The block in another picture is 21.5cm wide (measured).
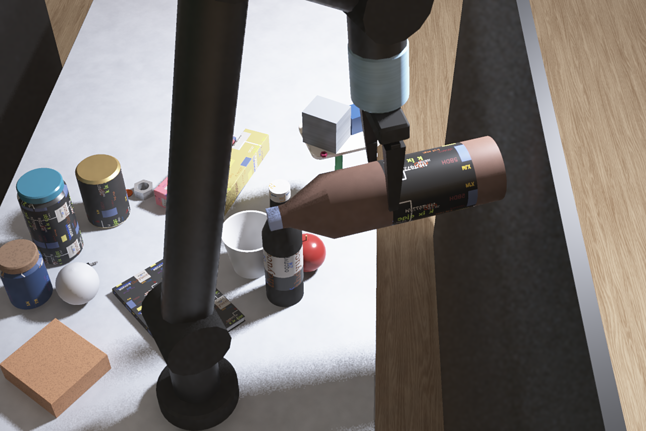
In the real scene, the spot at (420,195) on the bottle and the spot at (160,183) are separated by 56.8cm, point to point.
